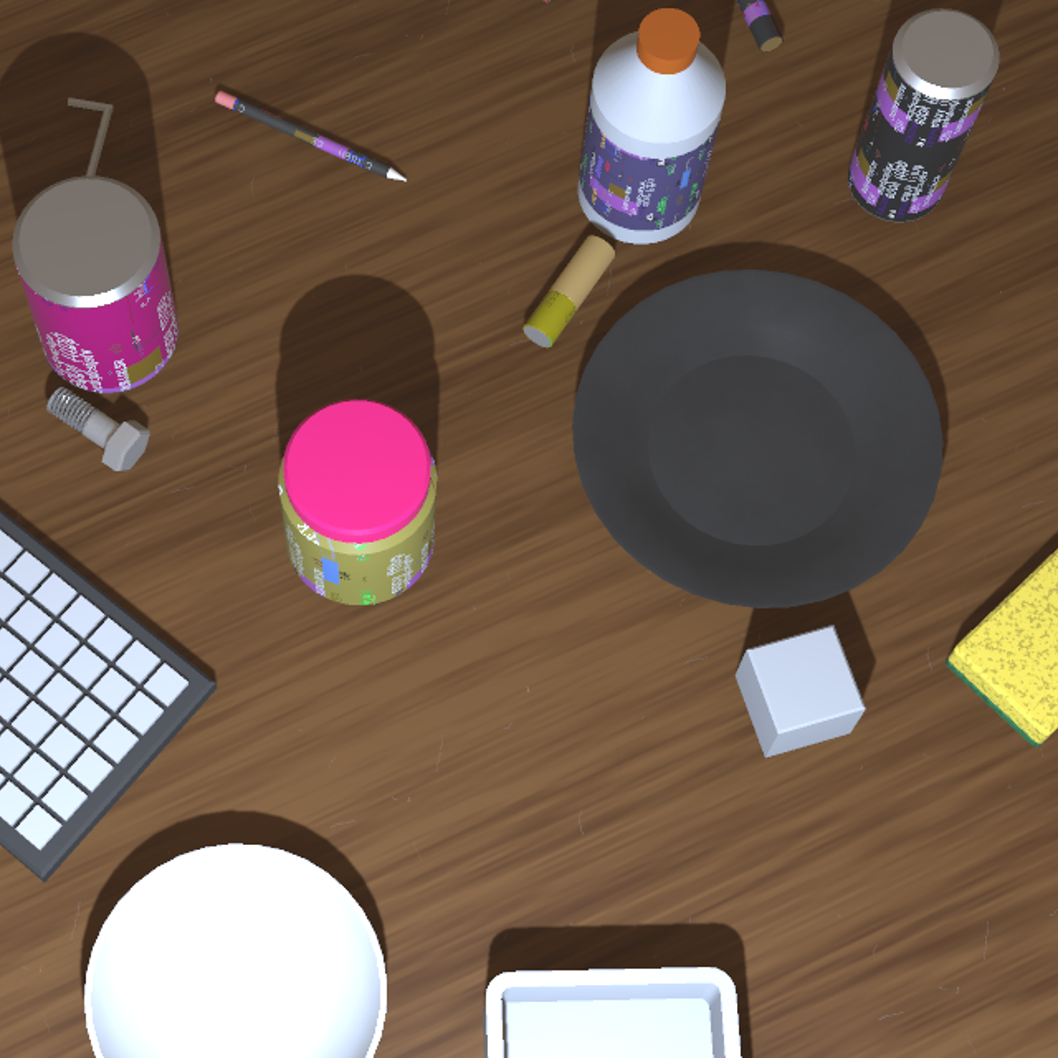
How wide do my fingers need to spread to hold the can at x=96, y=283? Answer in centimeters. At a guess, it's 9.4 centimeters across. 7.1 centimeters, roughly.
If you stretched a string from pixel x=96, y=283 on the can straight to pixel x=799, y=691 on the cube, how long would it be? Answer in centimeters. Straight line: 39.8 centimeters.
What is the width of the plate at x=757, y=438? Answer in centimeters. I'd put it at 19 centimeters.
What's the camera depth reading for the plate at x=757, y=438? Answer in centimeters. Maybe 123.5 centimeters.
